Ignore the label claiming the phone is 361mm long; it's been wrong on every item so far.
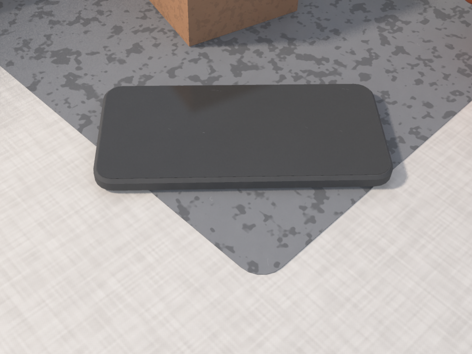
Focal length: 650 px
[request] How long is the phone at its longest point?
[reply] About 148mm
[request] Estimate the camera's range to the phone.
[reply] About 334mm
